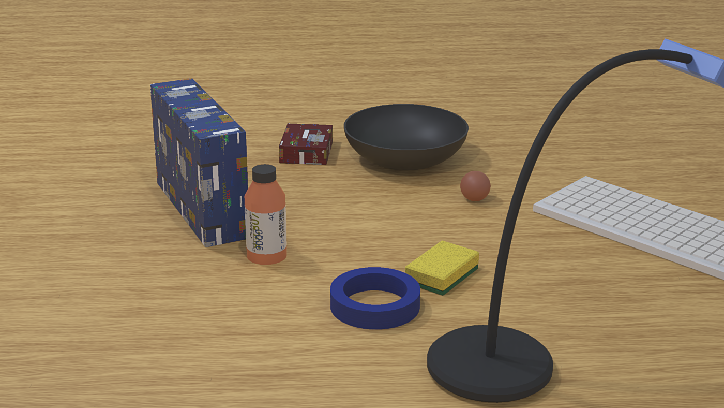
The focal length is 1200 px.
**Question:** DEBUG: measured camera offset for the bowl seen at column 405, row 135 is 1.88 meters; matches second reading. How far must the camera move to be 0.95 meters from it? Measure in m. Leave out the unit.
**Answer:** 0.93

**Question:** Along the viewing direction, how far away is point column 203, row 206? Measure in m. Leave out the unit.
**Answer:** 1.54

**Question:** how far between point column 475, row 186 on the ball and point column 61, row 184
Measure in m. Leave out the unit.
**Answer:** 0.6

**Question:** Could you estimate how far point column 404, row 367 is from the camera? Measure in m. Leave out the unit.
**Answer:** 1.31

